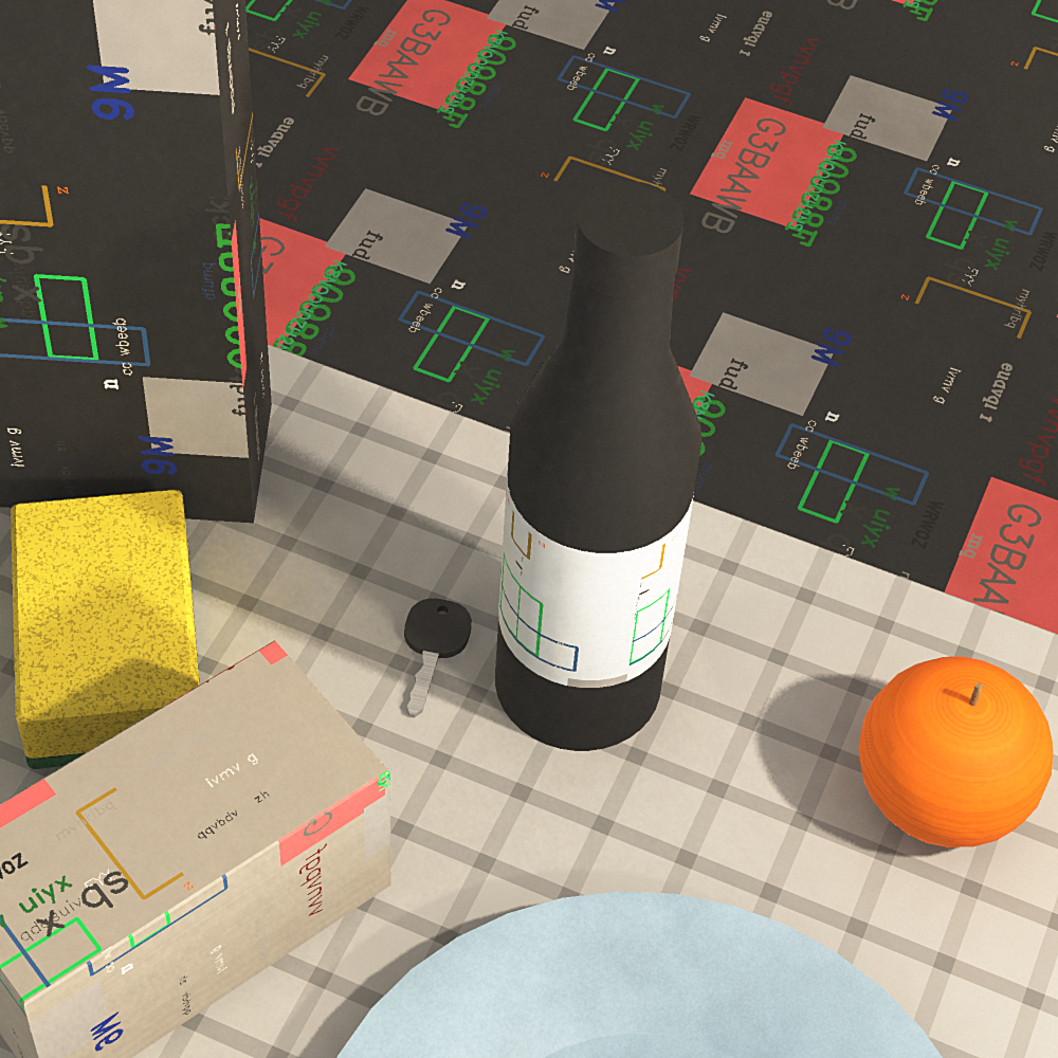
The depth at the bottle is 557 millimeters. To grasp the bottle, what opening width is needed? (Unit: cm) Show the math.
Distance from the camera ≈ 55.7 cm, as given
Edge pixels: (509, 450), (695, 480)
Apparent span = √((695 - 509)² + (480 - 450)²) = 188 px
Focal length ≈ 2280 px
Physical span = distance from the camera × apparent span / focal length = 55.7 × 188 / 2280 = 4.6 cm
